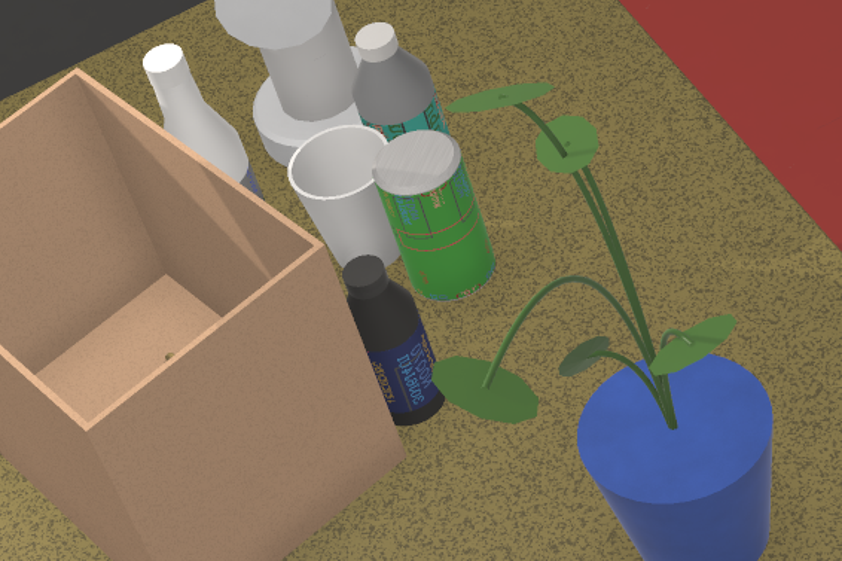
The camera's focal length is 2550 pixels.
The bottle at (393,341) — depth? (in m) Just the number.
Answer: 1.77
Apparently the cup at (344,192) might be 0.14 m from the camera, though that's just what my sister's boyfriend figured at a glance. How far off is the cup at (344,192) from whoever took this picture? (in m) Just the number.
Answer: 1.97
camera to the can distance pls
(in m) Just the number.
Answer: 1.84
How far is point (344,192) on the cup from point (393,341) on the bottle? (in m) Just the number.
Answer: 0.22
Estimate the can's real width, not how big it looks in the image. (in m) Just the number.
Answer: 0.06
